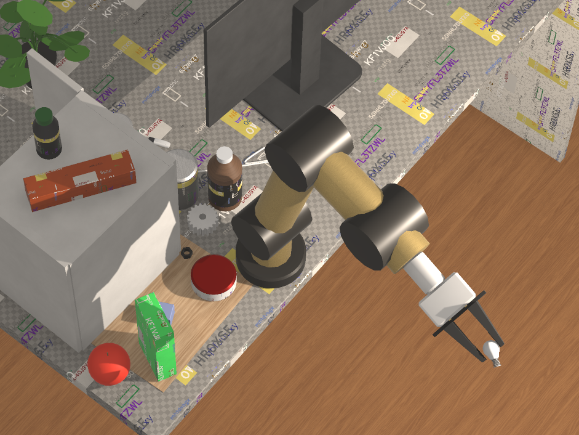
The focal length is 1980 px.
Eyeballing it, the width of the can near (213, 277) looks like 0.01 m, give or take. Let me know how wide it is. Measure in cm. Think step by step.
Depth: about 366.3 cm
Edges: (191, 277), (236, 277)
Apparent span = 236 - 191 = 45 px
Actual span = depth * apparent span / focal length = 366.3 * 45 / 1980 = 8.3 cm
